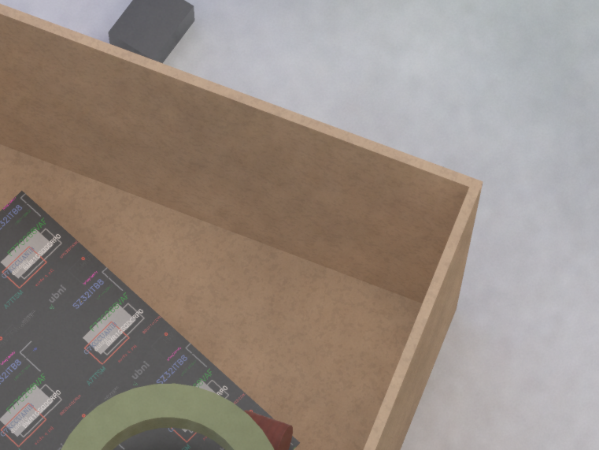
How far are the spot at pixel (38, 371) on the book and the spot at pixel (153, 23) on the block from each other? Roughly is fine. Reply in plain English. The vector from the spot at pixel (38, 371) on the book to the spot at pixel (153, 23) on the block has a length of 20 cm.
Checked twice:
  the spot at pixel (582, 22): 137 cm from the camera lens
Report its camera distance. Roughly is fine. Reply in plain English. The distance between the lens and the spot at pixel (582, 22) is 137 cm.
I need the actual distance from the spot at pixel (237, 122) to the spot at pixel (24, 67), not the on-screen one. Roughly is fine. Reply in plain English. The direct distance between the spot at pixel (237, 122) and the spot at pixel (24, 67) works out to 11 cm.
